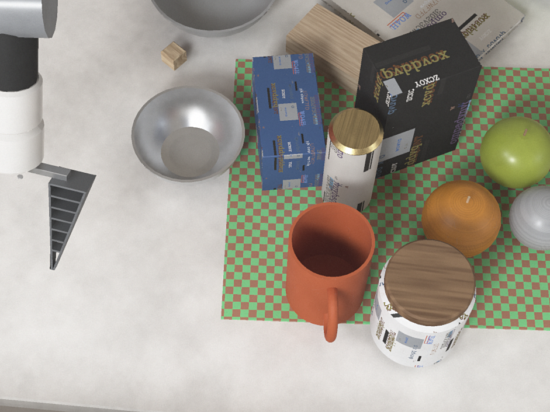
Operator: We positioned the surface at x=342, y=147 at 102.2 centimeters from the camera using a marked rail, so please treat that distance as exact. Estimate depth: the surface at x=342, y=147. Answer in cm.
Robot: No need to estimate: it's 102.2 centimetres.
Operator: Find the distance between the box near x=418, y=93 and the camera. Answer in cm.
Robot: The depth is 103.1 centimetres.
